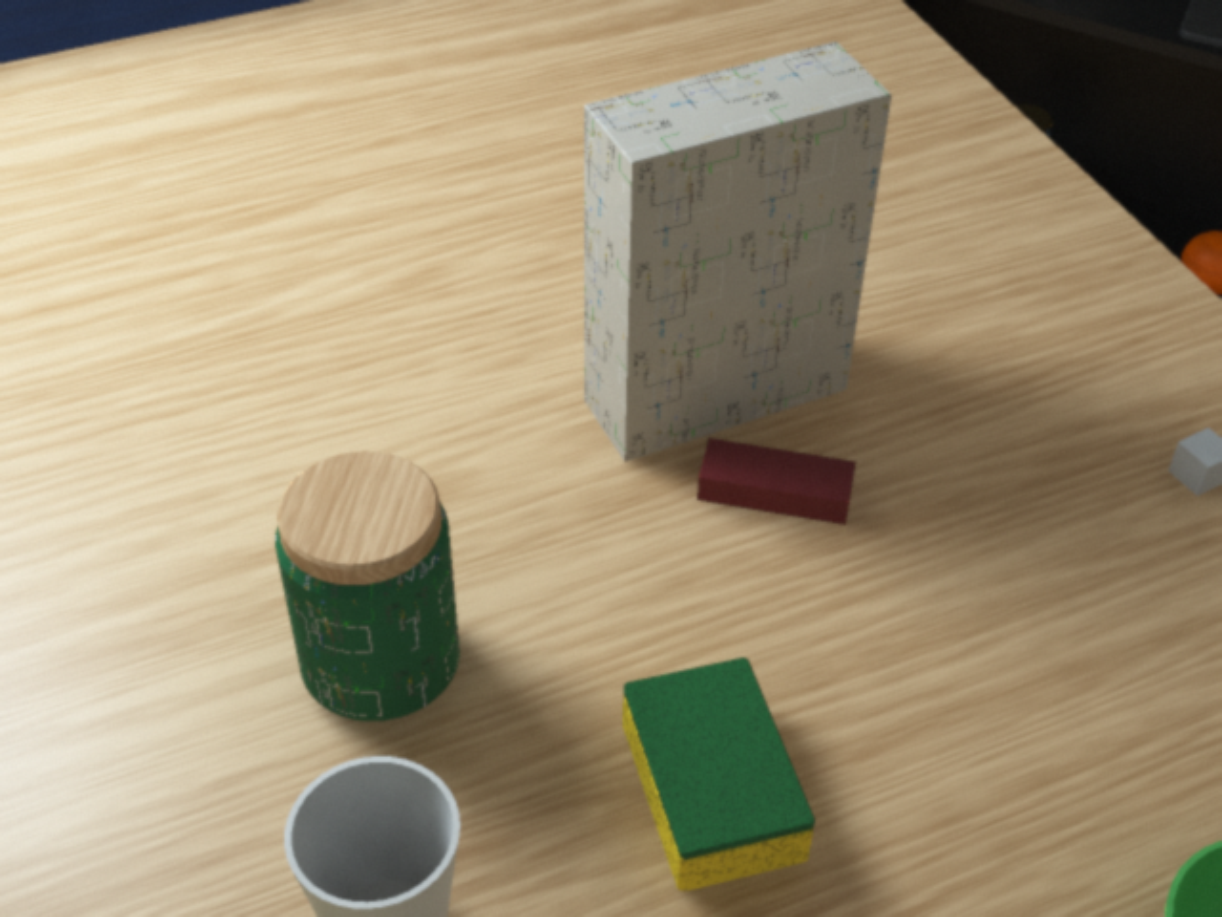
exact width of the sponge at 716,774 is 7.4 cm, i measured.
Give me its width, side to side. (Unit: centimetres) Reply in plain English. 7.4 cm
